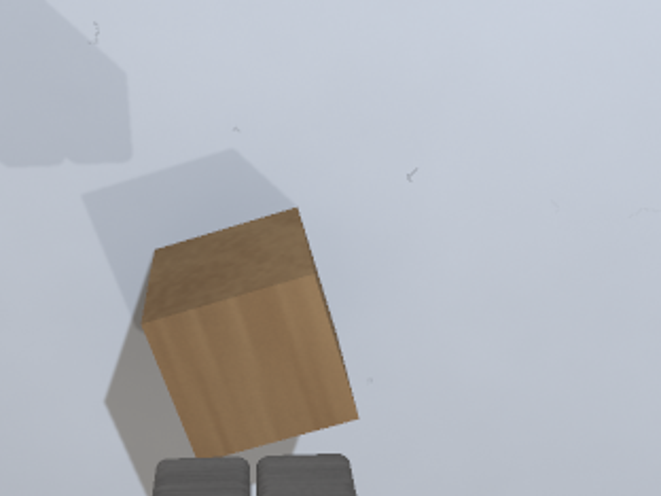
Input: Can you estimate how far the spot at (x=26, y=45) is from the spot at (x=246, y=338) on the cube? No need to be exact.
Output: 8 cm
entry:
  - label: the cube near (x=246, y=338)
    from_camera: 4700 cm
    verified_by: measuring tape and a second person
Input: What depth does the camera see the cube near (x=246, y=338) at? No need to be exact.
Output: 4700 cm can't be right. It looks like about 17 cm.
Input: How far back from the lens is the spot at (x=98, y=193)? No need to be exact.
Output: 19 cm
